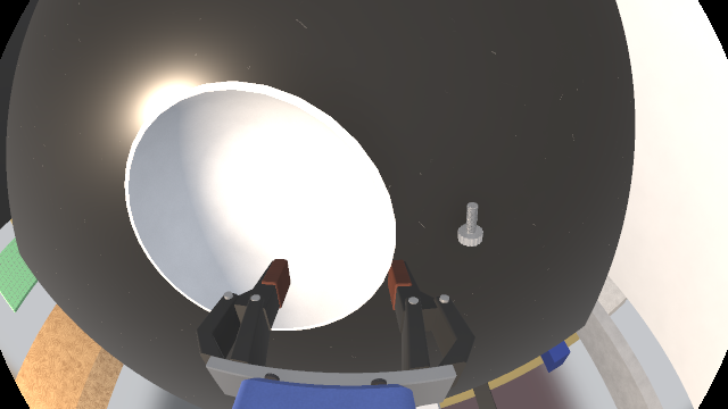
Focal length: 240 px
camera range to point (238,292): 6 inches
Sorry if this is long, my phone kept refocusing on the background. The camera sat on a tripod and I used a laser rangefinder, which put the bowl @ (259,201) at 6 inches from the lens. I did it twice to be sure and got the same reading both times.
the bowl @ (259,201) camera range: 6 inches
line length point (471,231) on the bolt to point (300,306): 5 inches
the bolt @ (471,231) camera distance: 7 inches
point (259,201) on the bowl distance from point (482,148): 6 inches
